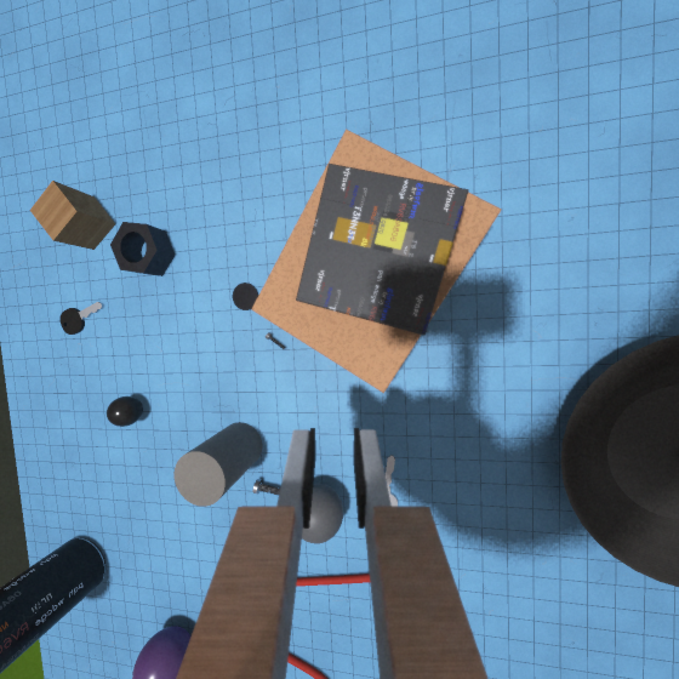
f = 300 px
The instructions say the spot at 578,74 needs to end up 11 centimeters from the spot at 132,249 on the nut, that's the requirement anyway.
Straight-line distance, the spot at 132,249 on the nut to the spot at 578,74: 34.8 centimeters.
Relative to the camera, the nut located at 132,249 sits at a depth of 25.2 centimeters.
